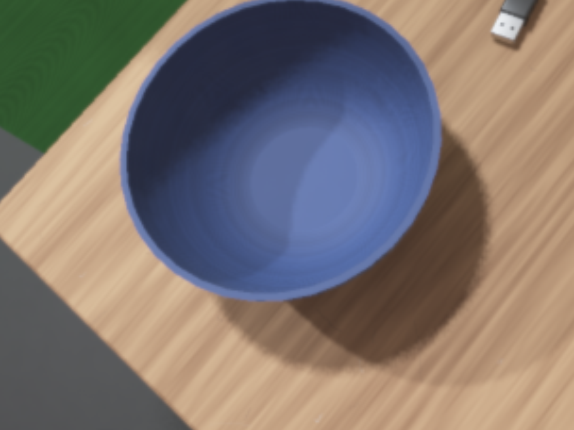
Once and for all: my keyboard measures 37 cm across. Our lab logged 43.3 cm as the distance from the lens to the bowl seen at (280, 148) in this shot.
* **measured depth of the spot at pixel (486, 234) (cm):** 38.3
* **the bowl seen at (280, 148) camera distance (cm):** 43.3
